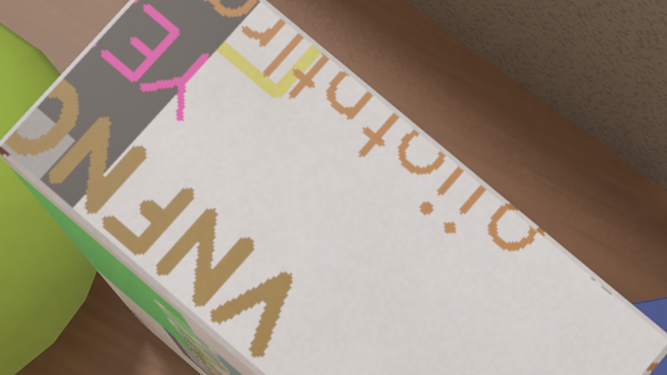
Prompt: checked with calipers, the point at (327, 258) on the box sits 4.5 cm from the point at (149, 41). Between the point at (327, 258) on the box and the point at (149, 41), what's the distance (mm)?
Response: 45 mm

